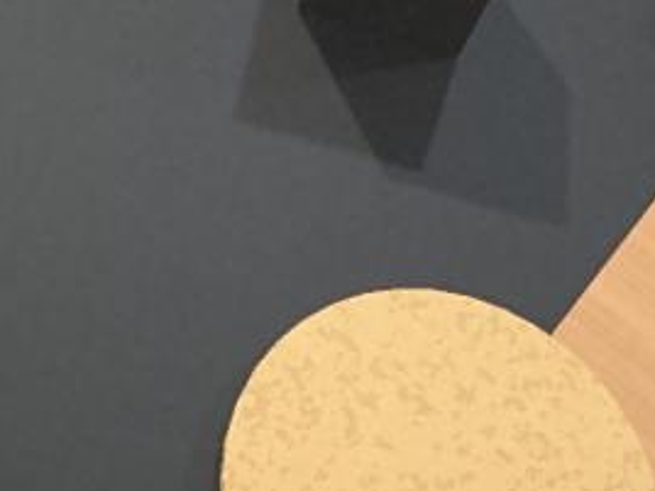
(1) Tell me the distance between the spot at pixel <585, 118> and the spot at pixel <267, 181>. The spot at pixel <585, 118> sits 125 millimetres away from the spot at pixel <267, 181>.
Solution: 125 millimetres
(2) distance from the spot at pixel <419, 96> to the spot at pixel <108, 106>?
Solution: 106 millimetres
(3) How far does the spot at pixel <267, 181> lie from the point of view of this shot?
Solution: 286 millimetres
